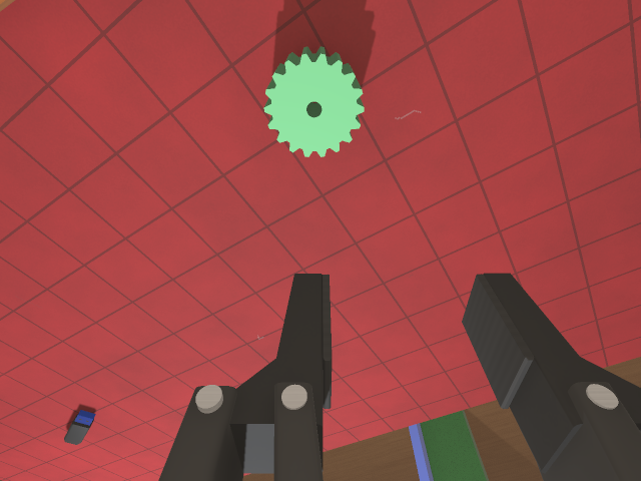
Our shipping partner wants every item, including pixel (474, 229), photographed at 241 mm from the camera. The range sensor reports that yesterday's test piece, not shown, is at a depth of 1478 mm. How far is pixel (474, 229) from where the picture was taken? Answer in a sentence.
The range from the camera to pixel (474, 229) is 187 mm.
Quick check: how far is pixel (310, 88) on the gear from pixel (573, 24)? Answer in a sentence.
In the real scene, pixel (310, 88) on the gear and pixel (573, 24) are separated by 105 mm, point to point.
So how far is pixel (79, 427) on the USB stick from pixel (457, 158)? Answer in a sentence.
Going straight from pixel (79, 427) on the USB stick to pixel (457, 158) covers 346 mm.
